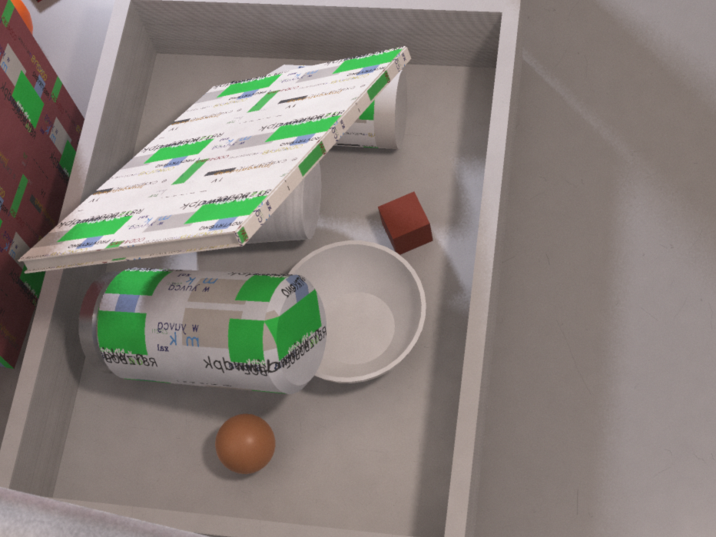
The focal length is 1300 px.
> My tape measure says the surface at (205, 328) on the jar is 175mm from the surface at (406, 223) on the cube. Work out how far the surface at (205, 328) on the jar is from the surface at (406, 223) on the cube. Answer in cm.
17.5 centimetres
